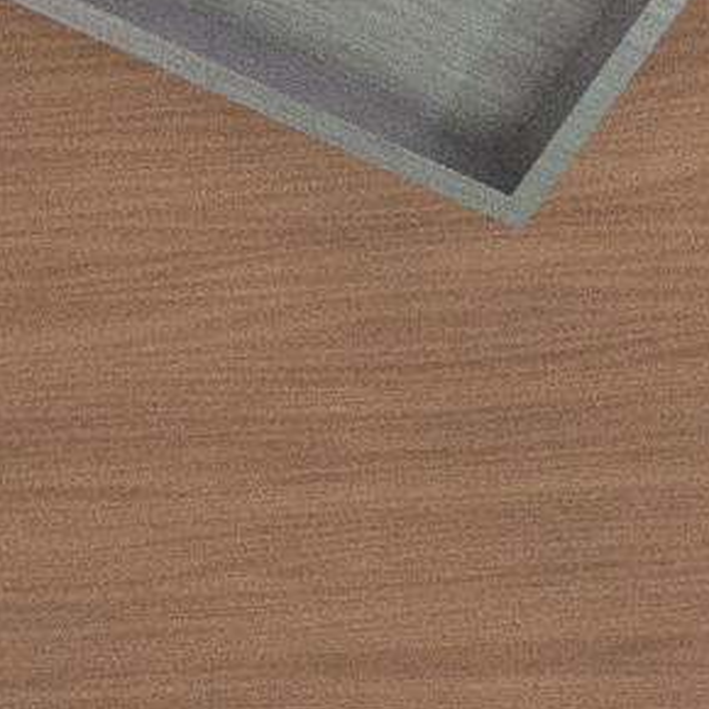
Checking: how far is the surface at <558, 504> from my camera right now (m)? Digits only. 0.424
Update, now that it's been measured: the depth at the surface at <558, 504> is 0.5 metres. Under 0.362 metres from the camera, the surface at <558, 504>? no
